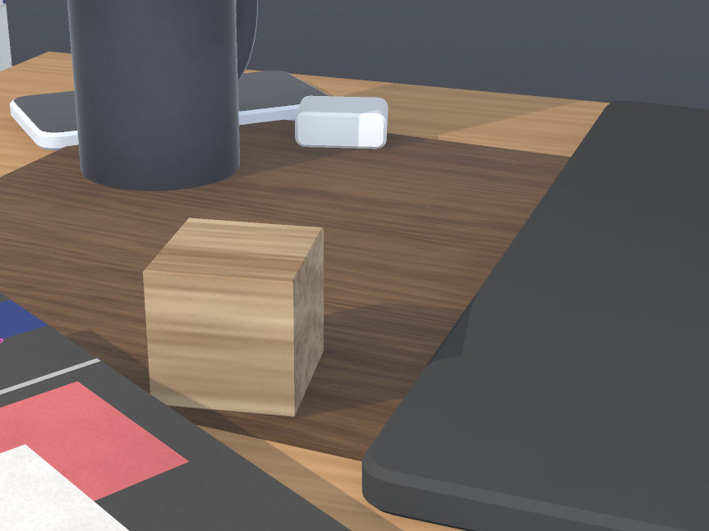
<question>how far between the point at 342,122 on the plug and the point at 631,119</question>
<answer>approx 13.3cm</answer>
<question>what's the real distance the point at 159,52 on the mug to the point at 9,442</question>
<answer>Close to 22.8cm.</answer>
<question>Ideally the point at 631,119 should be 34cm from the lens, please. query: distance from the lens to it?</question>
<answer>Around 56cm.</answer>
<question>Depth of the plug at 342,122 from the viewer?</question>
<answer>54.1cm from the camera.</answer>
